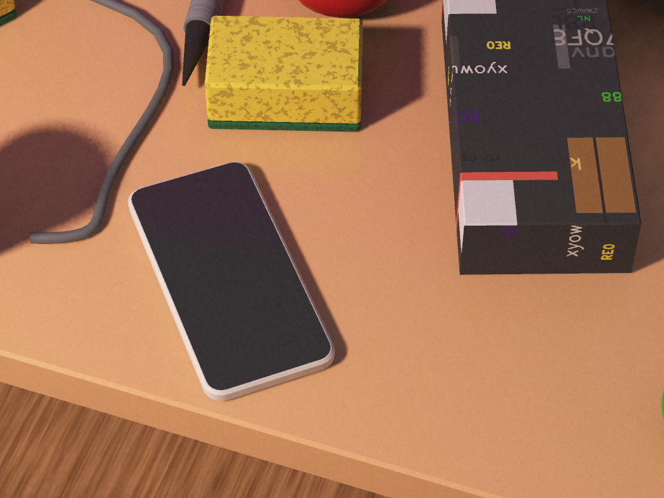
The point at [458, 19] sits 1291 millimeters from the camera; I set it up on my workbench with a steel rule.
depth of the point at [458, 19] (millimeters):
1291
